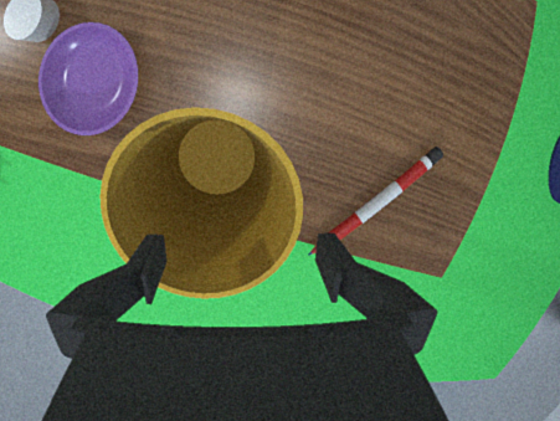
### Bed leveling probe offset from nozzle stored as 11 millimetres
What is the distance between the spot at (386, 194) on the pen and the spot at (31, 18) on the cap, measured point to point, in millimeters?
They're about 295 millimetres apart.

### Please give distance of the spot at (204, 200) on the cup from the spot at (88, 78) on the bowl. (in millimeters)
I'd say 125 millimetres.

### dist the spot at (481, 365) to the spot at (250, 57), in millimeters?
I get 489 millimetres.

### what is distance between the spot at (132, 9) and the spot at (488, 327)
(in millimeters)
Close to 501 millimetres.

